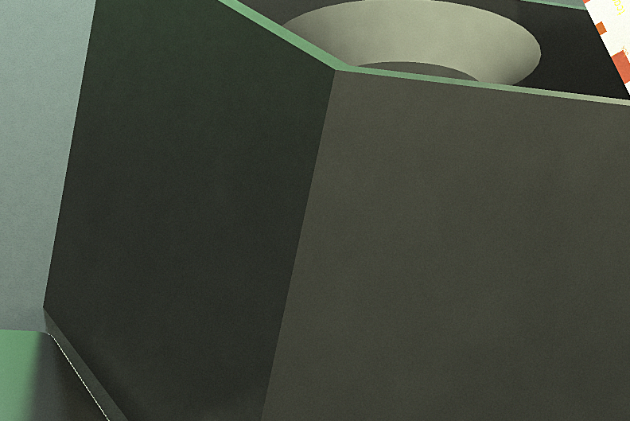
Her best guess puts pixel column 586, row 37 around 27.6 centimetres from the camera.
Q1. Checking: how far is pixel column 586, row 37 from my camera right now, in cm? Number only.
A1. 108.7

